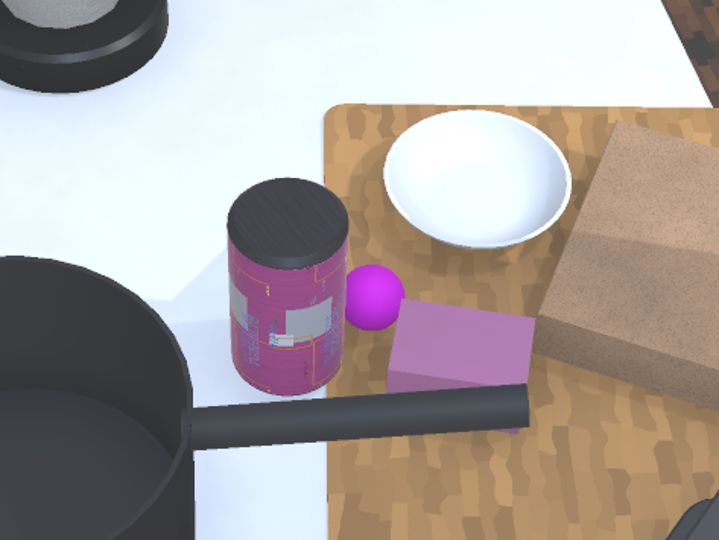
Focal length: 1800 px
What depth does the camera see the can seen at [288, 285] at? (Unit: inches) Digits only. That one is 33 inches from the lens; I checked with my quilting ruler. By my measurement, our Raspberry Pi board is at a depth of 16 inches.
33

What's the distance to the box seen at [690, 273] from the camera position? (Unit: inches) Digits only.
37

